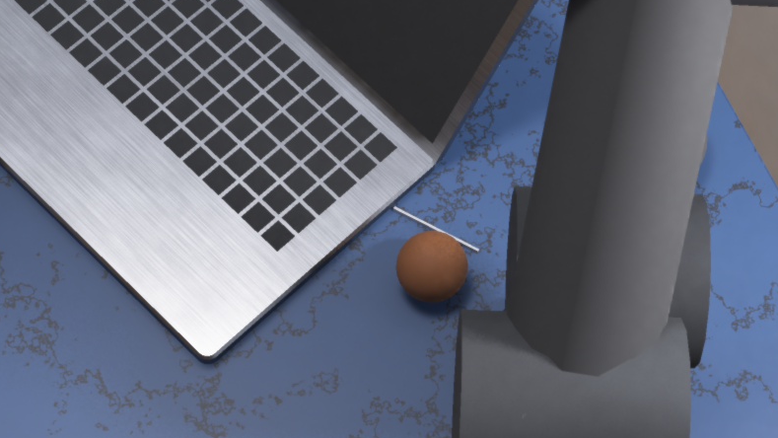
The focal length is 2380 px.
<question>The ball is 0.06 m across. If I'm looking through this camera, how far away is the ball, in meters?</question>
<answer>2.03 m</answer>
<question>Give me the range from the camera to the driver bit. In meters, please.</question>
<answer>2.11 m</answer>
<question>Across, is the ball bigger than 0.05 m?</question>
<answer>yes</answer>
